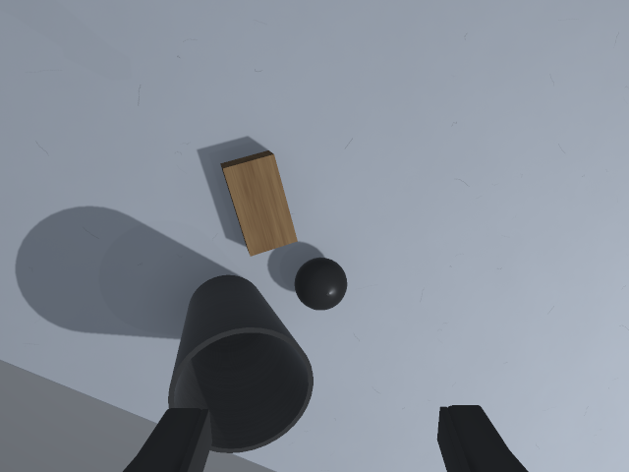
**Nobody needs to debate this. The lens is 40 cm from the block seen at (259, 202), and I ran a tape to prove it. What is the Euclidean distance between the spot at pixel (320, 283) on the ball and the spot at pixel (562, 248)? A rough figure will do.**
30 cm

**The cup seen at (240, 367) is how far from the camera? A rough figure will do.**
42 cm

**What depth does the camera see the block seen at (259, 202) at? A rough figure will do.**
40 cm

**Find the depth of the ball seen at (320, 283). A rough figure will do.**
41 cm

